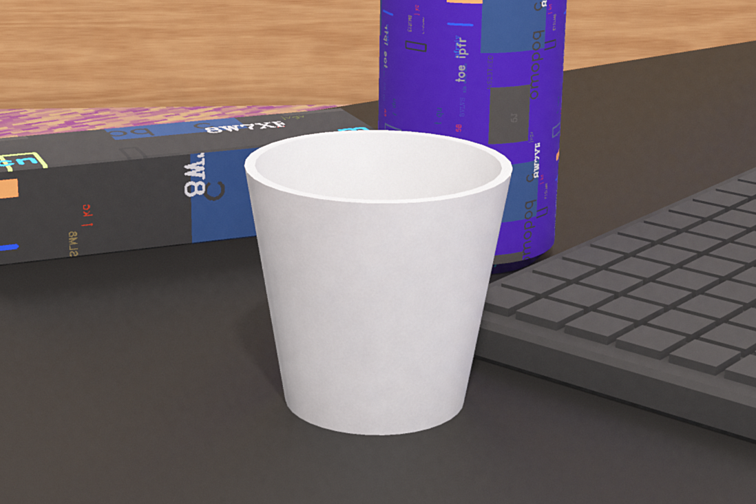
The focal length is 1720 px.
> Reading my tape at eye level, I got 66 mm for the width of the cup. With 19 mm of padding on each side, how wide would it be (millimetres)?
104 mm.
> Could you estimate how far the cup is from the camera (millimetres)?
486 mm.
